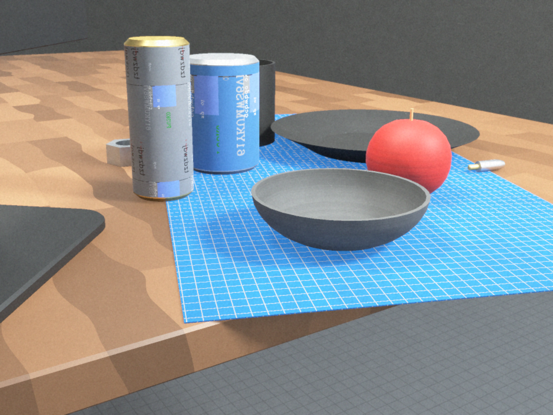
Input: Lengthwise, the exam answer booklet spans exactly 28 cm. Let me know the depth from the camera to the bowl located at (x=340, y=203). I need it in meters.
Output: 0.535 m
